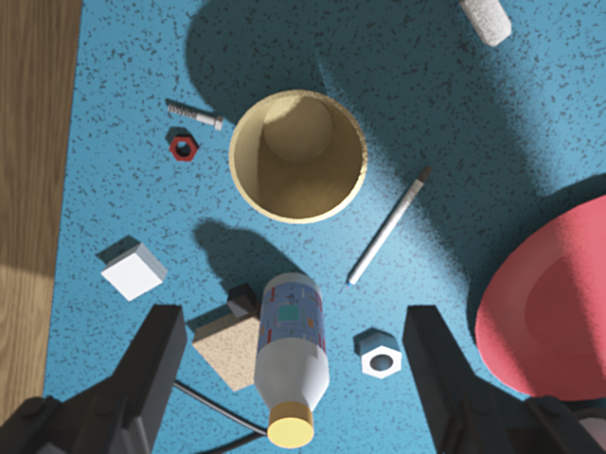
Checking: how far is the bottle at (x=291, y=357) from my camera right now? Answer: It's about 29.6 cm away.
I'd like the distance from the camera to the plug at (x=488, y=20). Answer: The plug at (x=488, y=20) sits about 28.2 cm away.
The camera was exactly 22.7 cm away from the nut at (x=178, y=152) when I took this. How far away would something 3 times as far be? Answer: It works out to 68.1 cm.
